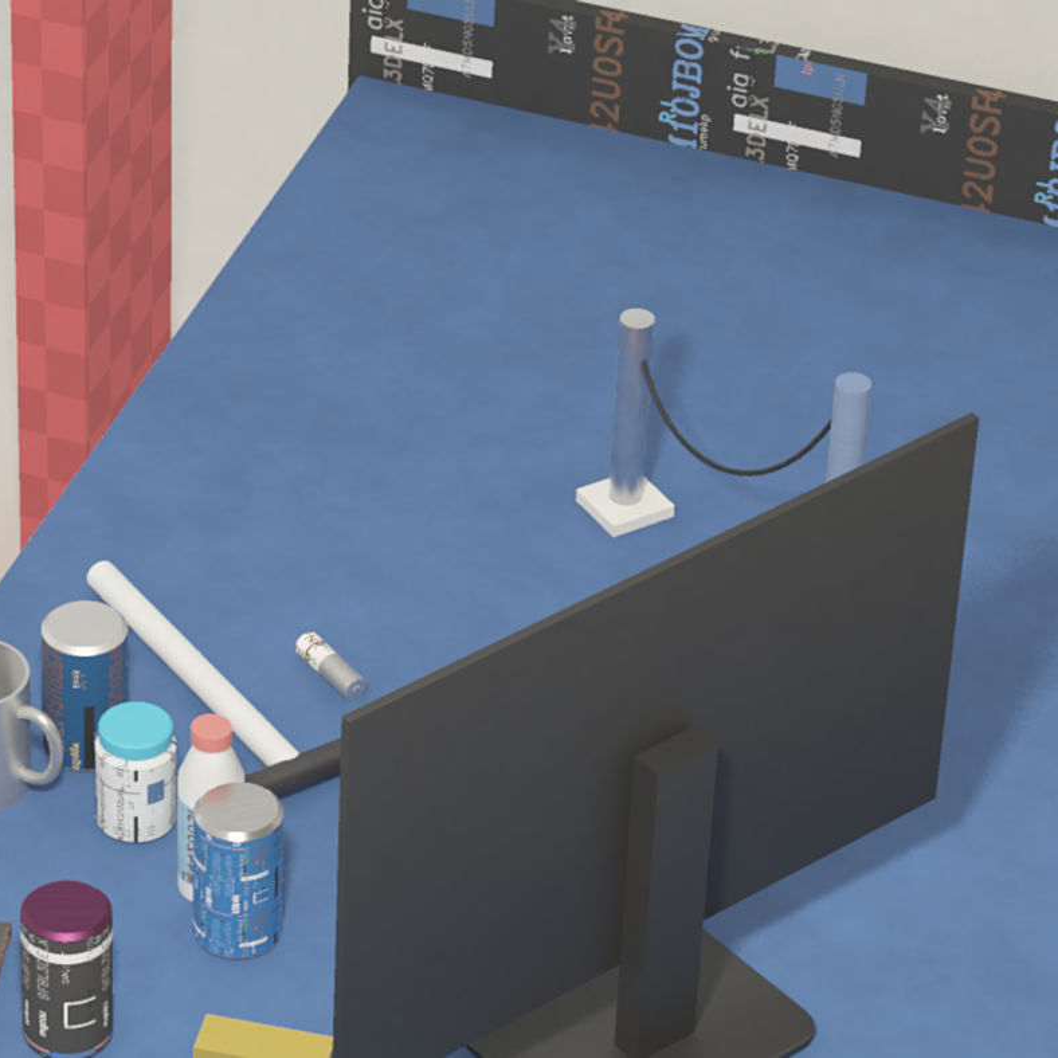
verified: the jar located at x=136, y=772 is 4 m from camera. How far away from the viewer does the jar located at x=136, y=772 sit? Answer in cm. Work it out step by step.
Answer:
Depth ≈ 400.0 cm (from the question)
Answer: 400.0 cm
